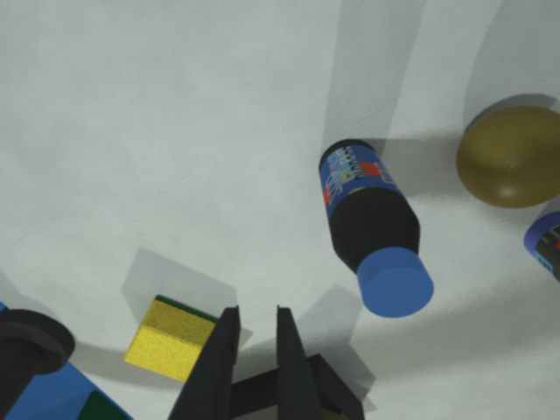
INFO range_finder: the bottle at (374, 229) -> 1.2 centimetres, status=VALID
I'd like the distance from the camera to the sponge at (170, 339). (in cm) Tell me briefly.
30.4 centimetres.
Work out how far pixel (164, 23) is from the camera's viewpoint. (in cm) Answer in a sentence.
I'd estimate 20.8 centimetres.
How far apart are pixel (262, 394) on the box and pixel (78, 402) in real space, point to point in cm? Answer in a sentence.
That's roughly 230.3 centimetres.
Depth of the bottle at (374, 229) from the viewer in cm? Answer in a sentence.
1.2 centimetres can't be right. It looks like about 15.2 centimetres.
